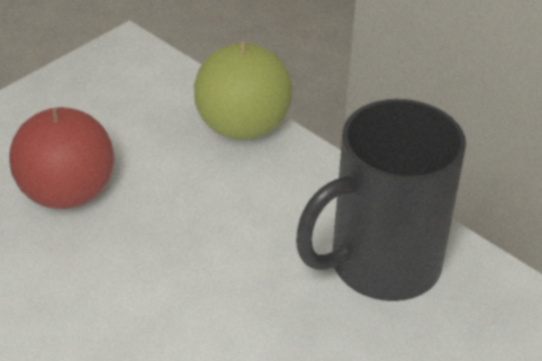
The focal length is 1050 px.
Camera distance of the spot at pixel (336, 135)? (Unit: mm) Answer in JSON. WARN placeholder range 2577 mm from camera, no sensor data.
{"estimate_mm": 2192}
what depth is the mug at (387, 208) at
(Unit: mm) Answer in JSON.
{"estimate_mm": 613}
